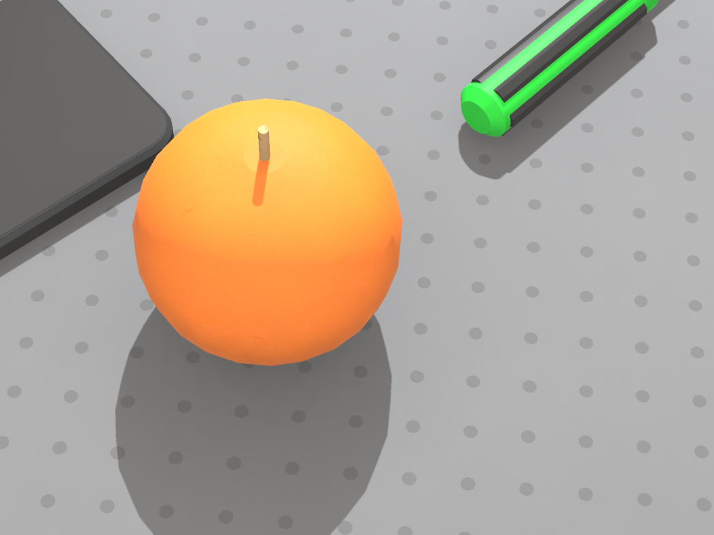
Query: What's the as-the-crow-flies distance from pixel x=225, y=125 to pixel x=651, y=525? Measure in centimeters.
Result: Approx. 14.1 cm
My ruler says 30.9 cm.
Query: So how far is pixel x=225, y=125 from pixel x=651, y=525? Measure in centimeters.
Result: 30.9 cm
